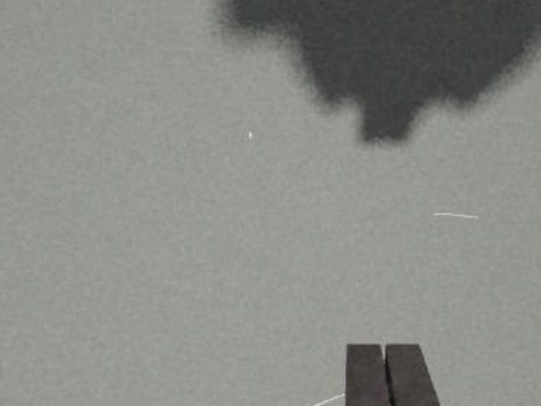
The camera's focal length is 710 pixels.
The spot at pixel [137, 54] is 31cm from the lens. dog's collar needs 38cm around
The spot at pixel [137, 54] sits 31cm from the camera.
